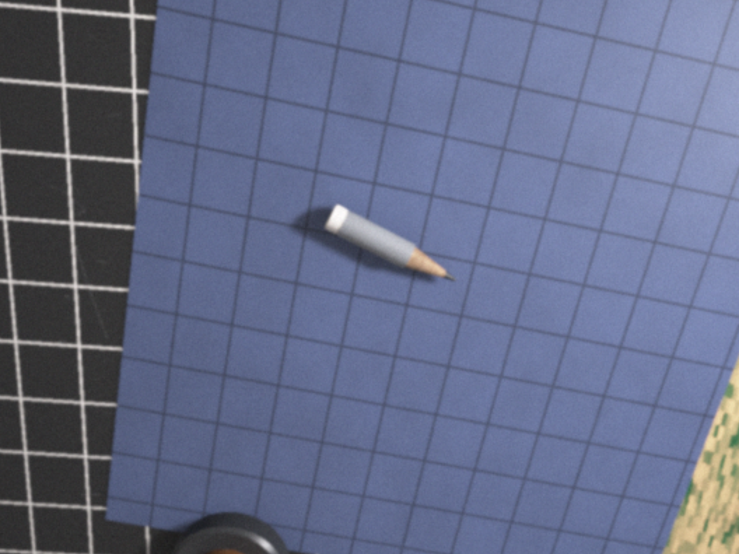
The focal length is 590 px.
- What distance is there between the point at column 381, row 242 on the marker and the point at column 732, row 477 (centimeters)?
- 109.9 centimetres.
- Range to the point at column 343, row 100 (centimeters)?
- 37.5 centimetres.
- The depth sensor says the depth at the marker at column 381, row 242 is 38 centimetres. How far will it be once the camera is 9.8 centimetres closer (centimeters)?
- 28.2 centimetres.
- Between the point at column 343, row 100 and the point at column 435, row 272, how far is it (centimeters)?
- 12.6 centimetres.
